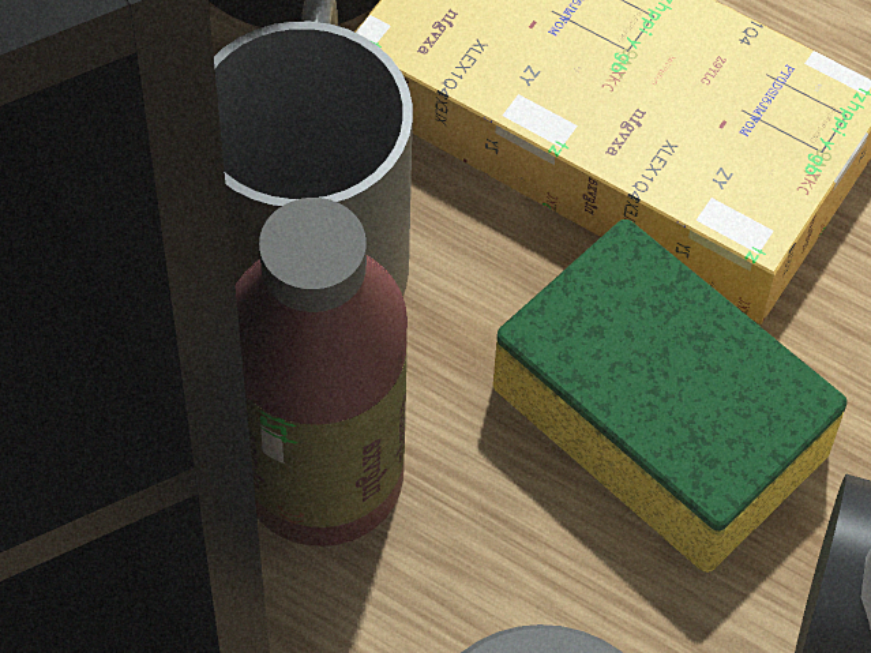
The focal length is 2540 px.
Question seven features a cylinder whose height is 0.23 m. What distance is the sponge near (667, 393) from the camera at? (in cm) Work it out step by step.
Actual size ≈ 10.2 cm
Endpoints: (547, 285), (787, 495)
Size in pixels = √((787 − 547)² + (495 − 285)²) = 319 px
Depth = focal length × actual size / size in pixels = 2540 × 10.2 / 319 = 81.2 cm
